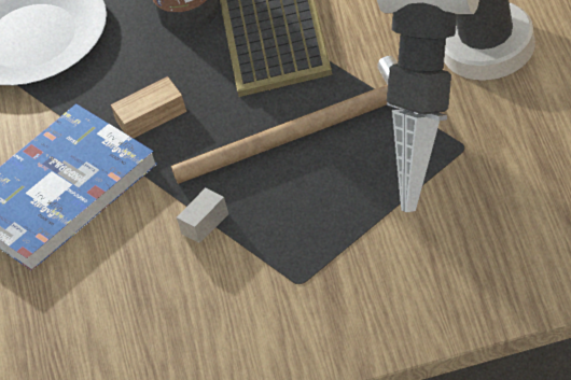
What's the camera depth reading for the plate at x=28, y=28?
roughly 3.49 metres
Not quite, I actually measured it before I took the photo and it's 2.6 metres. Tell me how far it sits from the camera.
2.6 metres
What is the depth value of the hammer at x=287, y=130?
roughly 2.4 metres
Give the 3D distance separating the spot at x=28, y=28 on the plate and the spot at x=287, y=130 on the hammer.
roughly 0.36 metres
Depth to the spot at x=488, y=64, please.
roughly 2.41 metres
